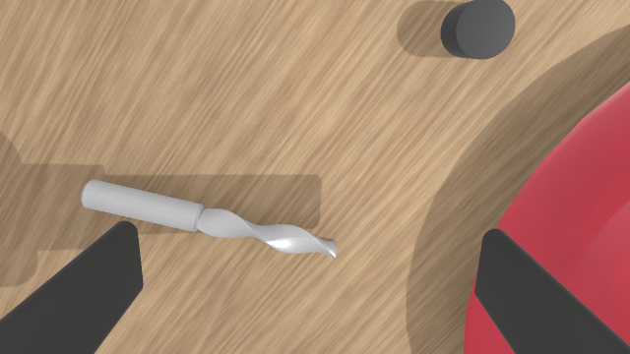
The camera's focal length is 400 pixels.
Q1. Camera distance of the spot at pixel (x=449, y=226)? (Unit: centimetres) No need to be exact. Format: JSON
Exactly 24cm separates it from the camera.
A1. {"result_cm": 24}

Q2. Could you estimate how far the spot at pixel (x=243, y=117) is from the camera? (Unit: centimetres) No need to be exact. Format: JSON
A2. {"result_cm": 22}

